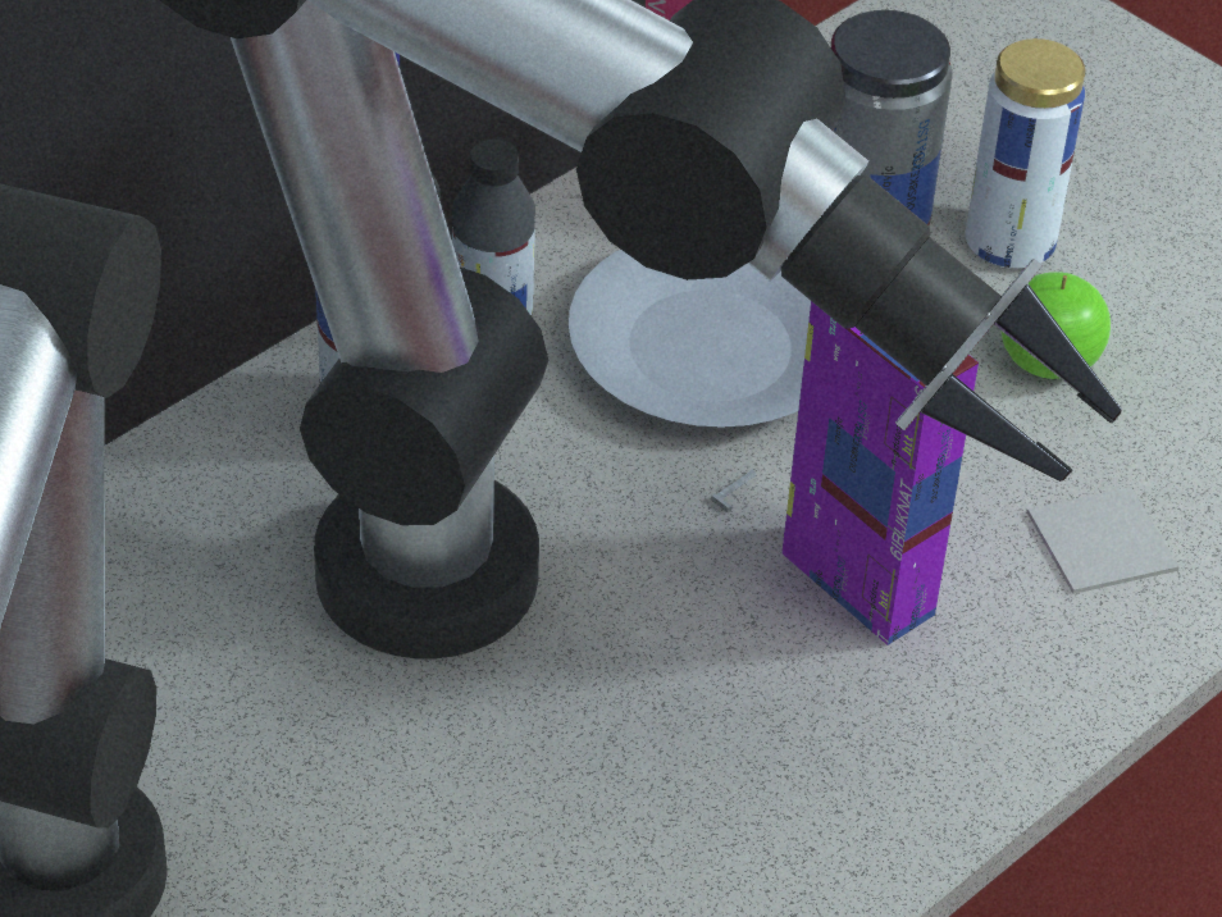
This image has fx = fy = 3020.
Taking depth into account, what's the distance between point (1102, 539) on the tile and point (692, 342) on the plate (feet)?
around 1ft
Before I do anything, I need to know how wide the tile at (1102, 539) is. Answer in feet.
around 0.2ft
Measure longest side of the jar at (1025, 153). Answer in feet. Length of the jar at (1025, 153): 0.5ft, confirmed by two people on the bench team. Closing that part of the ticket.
0.5ft
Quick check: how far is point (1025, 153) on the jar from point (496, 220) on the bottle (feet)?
around 1.1ft
